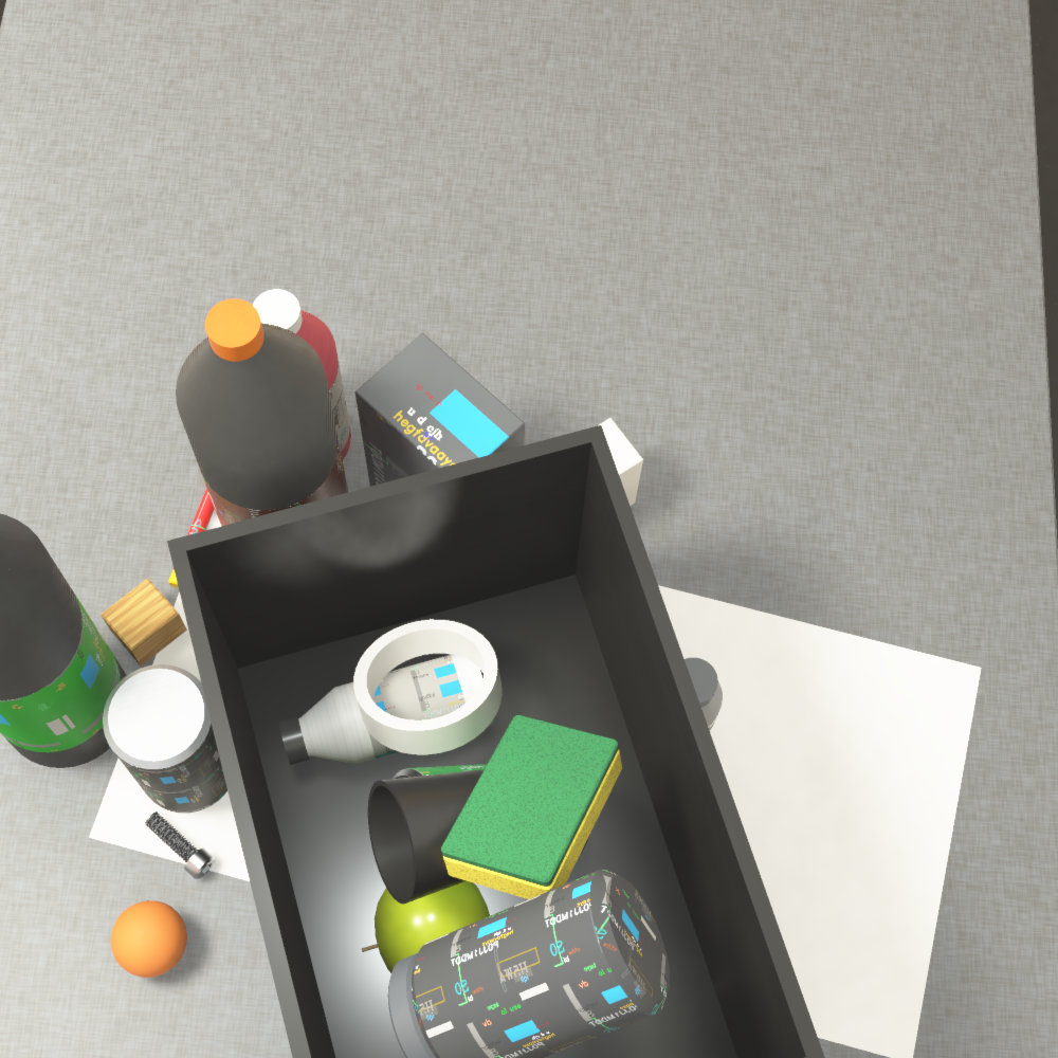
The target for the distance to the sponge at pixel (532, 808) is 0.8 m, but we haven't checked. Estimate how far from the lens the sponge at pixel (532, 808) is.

The sponge at pixel (532, 808) sits about 0.966 m away.

